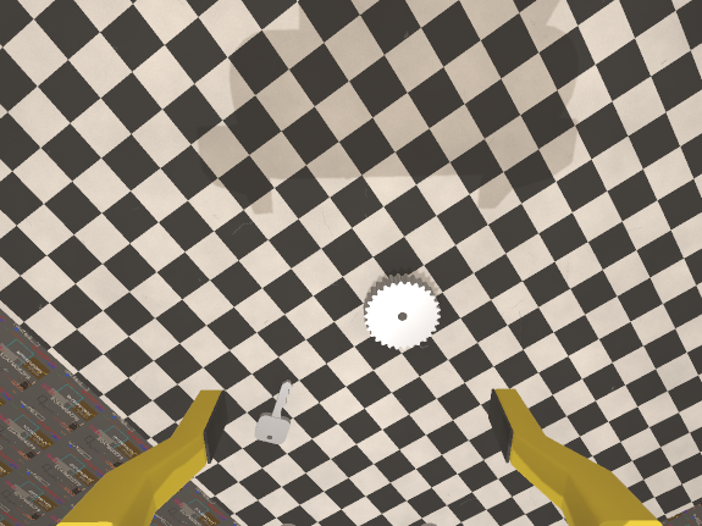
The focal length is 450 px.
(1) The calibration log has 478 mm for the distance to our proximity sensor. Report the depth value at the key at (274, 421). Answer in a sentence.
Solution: It's about 335 mm away.
